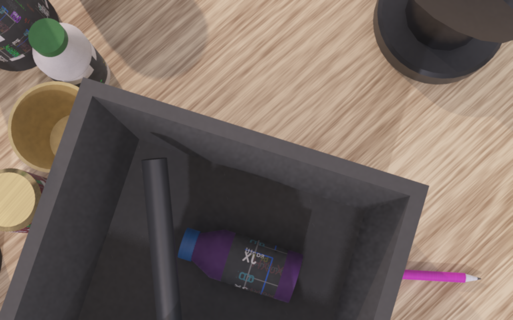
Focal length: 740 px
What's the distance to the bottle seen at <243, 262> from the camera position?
0.688m.
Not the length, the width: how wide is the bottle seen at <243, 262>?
0.047m.
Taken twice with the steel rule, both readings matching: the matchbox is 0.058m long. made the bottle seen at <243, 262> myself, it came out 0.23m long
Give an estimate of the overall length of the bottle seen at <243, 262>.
0.23m.
